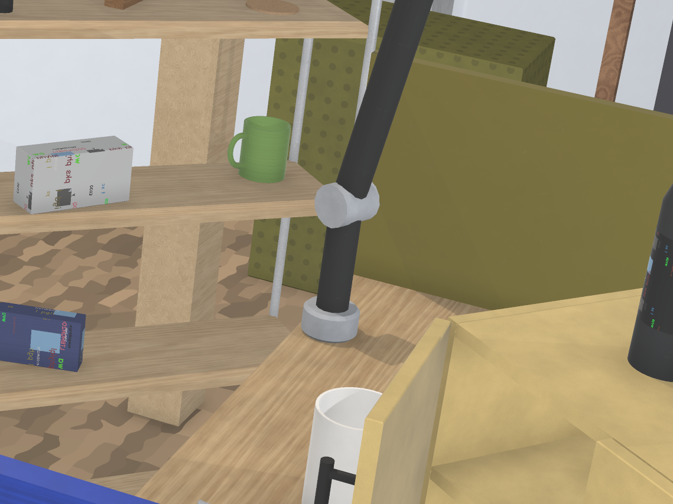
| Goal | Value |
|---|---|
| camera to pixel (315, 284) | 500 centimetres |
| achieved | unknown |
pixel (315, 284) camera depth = 391 centimetres
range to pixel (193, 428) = 323 centimetres
